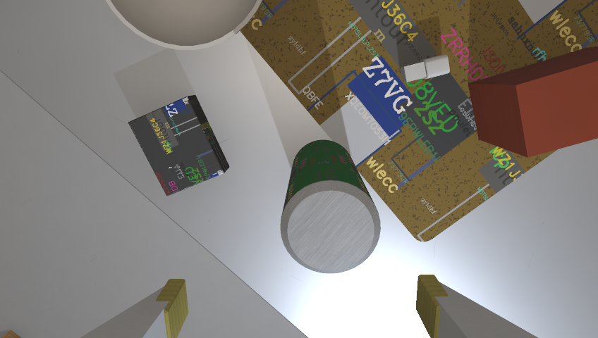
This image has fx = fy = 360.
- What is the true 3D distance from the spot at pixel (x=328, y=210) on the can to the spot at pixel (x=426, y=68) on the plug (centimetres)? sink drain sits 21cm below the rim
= 15.8
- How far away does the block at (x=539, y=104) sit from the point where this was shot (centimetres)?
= 22.9
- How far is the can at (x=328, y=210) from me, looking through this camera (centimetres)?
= 18.4
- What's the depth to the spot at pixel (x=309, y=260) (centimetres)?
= 19.2
